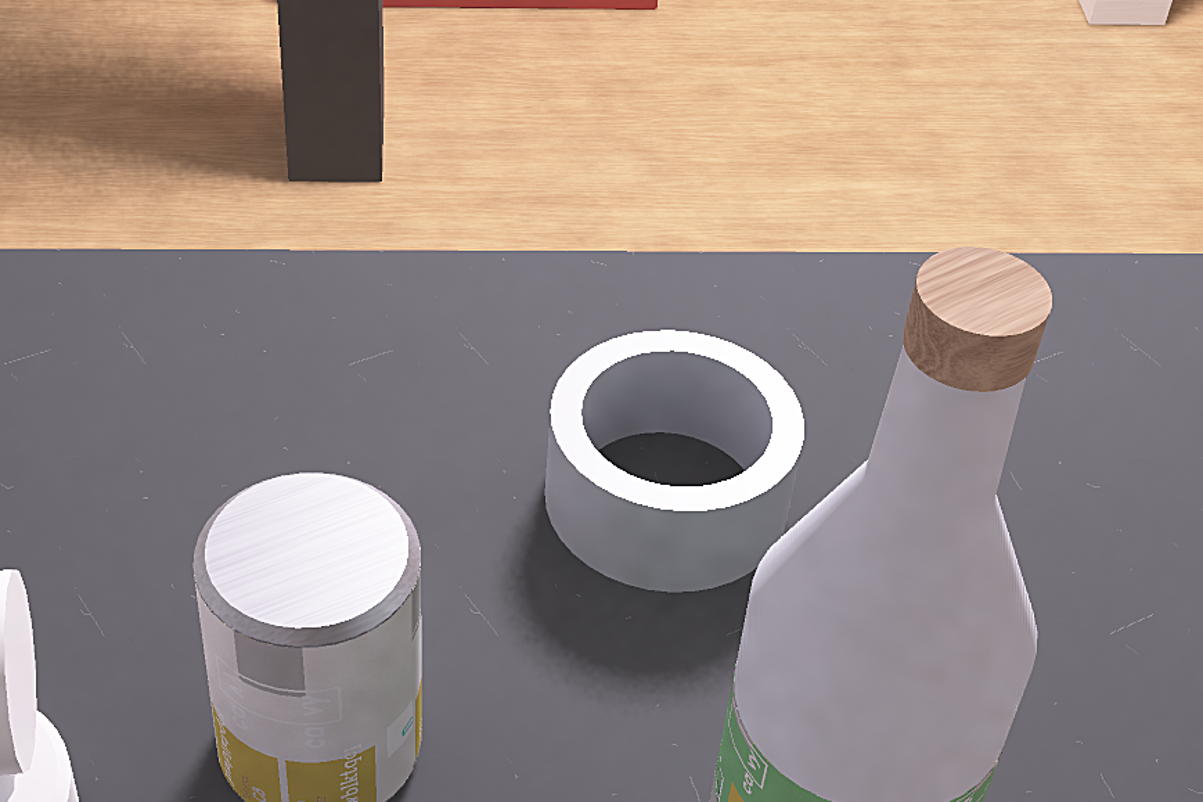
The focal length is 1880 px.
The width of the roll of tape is 9.6 centimetres.
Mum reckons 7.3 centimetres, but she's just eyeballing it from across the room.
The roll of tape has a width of 9.6 centimetres.
